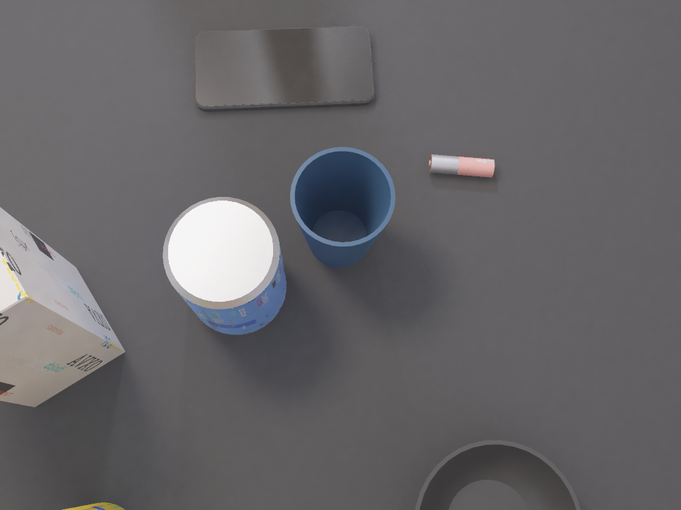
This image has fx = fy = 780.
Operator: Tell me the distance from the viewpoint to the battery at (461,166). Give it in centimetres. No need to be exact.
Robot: 61
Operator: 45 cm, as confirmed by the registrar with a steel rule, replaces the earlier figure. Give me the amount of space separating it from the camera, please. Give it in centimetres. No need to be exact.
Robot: 45
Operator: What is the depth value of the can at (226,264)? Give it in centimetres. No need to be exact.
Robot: 36
